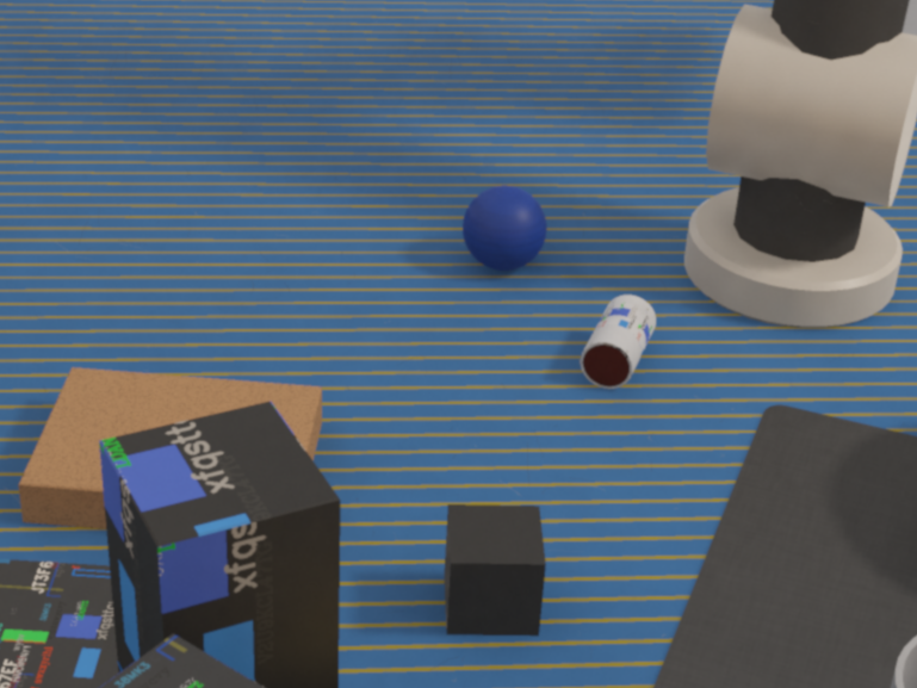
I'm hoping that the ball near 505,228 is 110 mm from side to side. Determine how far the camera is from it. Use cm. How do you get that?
Physical size ≈ 5.5 cm
Edges: (463, 228), (545, 228)
Apparent size = 545 − 463 = 82 px
Focal length ≈ 1770 px
Depth = focal length × physical size ÷ apparent size = 1770 × 5.5 ÷ 82 = 118.7 cm
